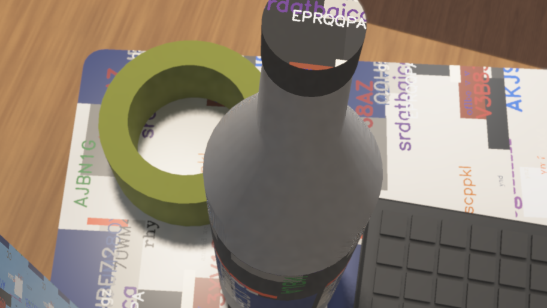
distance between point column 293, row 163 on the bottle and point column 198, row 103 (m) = 0.28
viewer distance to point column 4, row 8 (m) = 0.57
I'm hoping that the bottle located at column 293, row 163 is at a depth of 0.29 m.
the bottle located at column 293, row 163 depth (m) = 0.28
